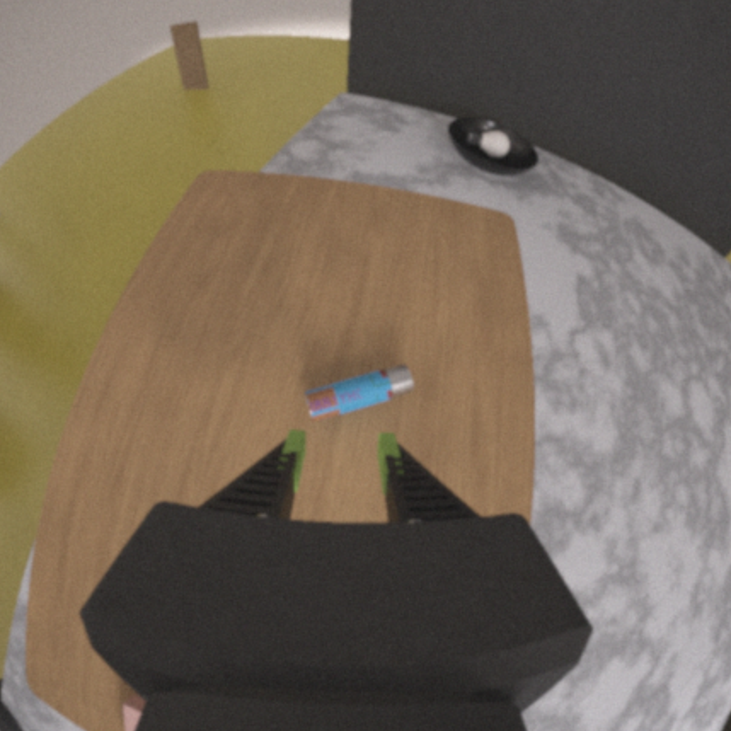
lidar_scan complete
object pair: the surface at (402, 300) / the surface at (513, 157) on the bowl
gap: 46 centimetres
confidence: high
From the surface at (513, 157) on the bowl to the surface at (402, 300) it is 46 centimetres.
